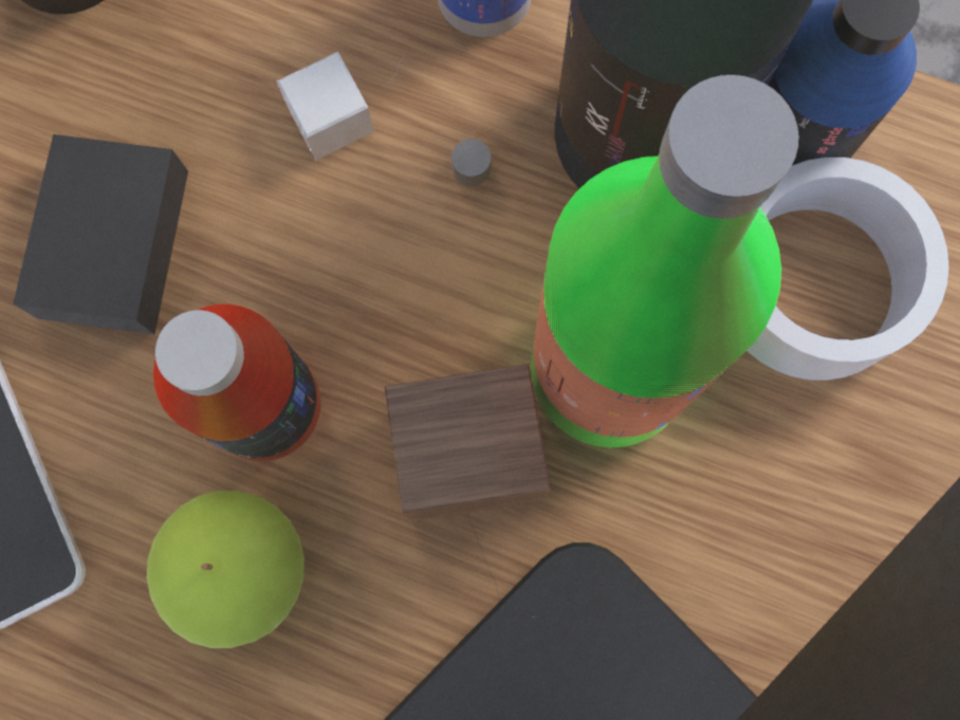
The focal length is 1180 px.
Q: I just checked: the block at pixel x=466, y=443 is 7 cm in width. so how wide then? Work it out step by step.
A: Physical size = 7.0 cm (from the question)
No estimate is needed, so the answer is 7.0 cm.
